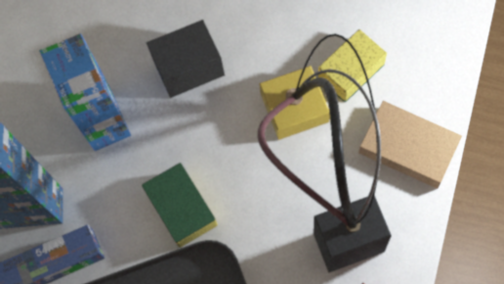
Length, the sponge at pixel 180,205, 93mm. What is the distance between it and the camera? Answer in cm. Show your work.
Actual span = 9.3 cm (from the question)
Endpoints: (161, 173), (199, 236)
Span in pixels = √((199 - 161)² + (236 - 173)²) = 74 px
Focal length ≈ 790 px
Depth = focal length × actual span / span in pixels = 790 × 9.3 / 74 = 99.3 cm
